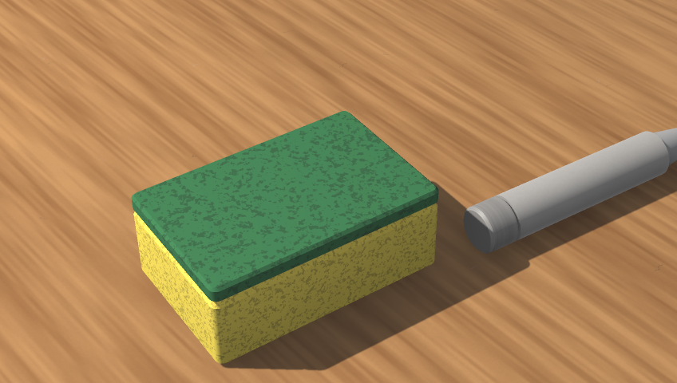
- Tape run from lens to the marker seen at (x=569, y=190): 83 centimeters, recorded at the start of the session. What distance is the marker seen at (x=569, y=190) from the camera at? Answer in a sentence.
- It's 83 centimeters.
